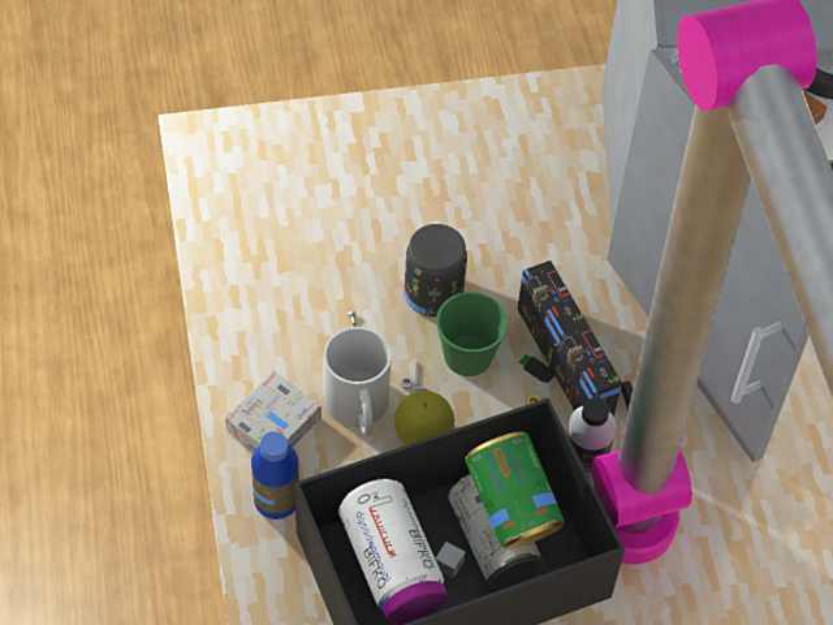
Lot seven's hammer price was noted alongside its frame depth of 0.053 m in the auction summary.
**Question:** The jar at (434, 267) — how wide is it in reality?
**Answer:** about 0.07 m

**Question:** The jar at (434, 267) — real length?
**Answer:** about 0.11 m

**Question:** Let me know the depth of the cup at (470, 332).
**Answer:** about 2.35 m

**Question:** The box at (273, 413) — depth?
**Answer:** about 2.25 m

